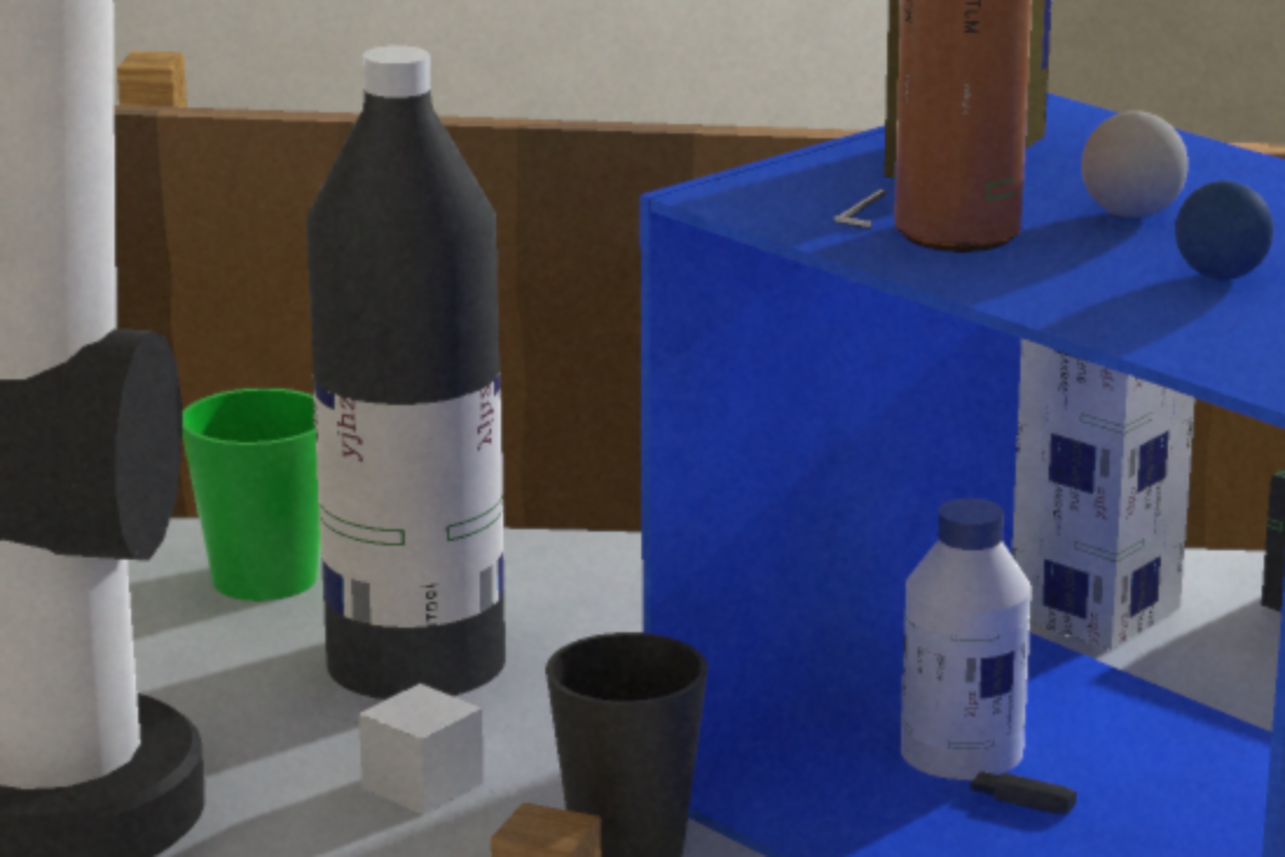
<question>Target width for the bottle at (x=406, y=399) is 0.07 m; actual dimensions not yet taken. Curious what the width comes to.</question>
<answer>About 0.08 m</answer>
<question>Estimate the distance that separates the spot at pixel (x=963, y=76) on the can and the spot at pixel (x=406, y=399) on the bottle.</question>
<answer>About 0.36 m</answer>
